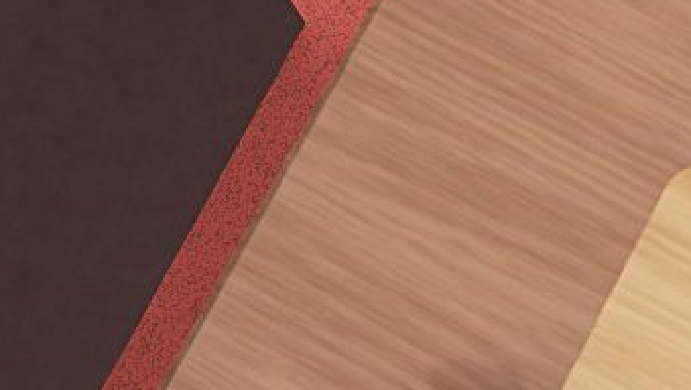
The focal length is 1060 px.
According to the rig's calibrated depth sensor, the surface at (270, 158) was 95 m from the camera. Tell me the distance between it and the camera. I think there's been a mix-up: it looks like 95 centimeters, not 95 m.
